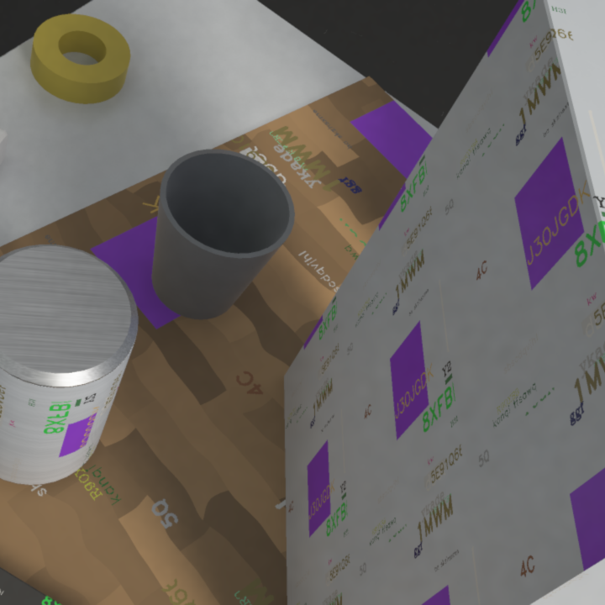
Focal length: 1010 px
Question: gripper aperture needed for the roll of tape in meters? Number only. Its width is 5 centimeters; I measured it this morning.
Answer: 0.05

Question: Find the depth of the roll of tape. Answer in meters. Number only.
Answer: 0.523

